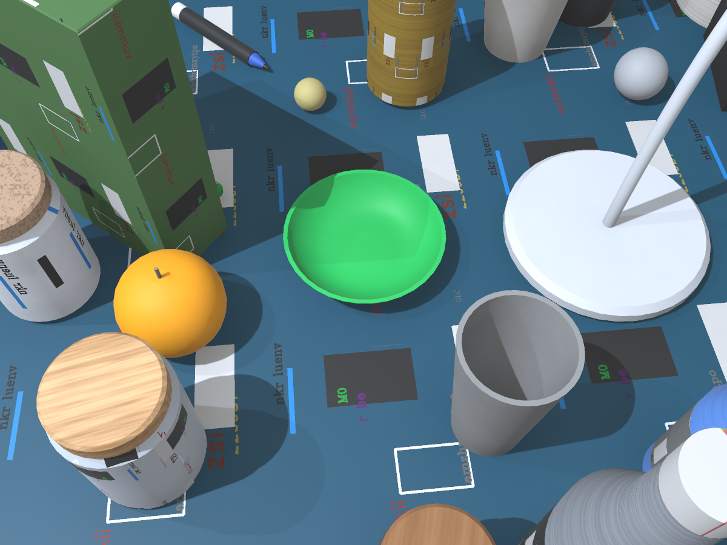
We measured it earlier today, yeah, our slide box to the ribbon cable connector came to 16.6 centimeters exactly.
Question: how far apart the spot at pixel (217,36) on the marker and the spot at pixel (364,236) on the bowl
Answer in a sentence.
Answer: The vector from the spot at pixel (217,36) on the marker to the spot at pixel (364,236) on the bowl has a length of 24.6 centimeters.

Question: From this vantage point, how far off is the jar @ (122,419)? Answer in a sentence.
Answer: The depth of the jar @ (122,419) is 35.5 centimeters.

